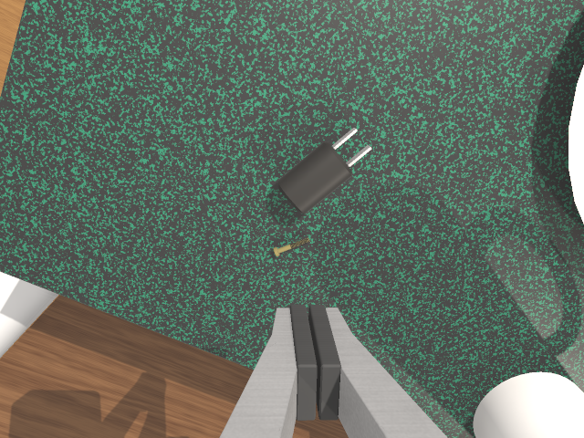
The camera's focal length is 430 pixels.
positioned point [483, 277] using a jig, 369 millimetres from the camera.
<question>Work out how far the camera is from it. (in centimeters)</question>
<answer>36.9 cm</answer>
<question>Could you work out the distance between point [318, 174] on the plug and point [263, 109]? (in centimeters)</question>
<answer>6.4 cm</answer>
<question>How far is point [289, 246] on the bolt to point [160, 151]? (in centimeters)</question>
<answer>12.5 cm</answer>
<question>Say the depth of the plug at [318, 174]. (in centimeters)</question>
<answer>30.3 cm</answer>
